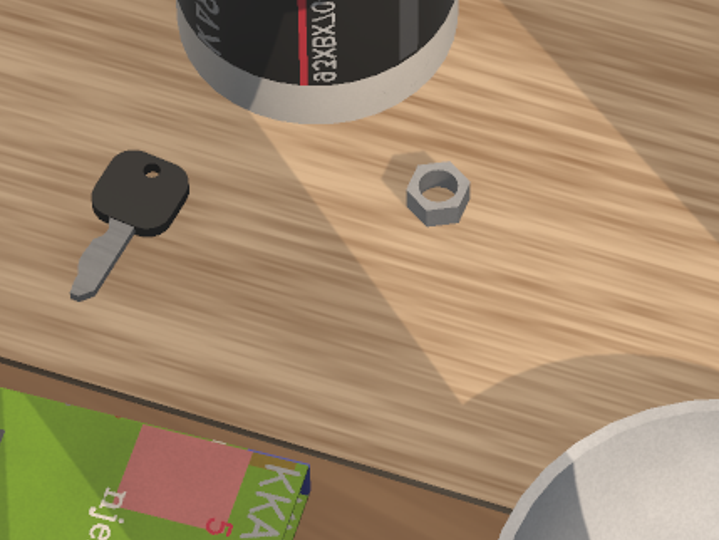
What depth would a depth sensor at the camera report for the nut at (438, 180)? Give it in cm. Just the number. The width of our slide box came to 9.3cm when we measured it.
106.4
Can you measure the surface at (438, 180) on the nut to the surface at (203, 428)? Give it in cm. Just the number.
8.3
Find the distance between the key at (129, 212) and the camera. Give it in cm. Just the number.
105.9
